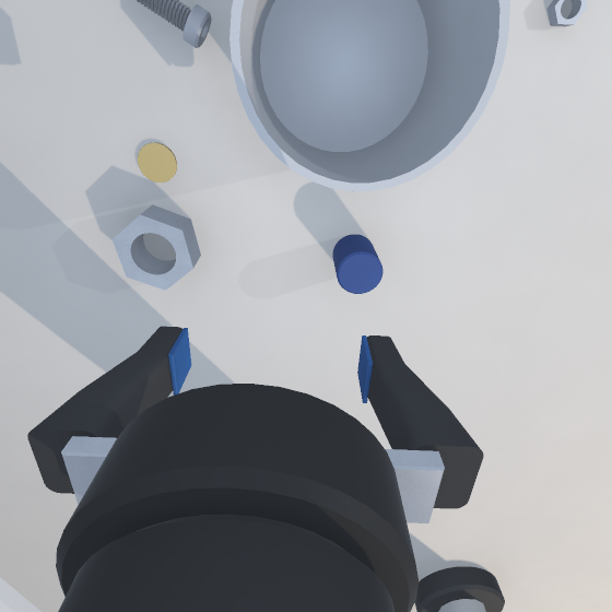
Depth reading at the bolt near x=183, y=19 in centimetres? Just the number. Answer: 17.5
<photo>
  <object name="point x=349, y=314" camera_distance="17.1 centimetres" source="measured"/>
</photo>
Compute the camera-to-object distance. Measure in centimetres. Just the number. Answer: 17.1
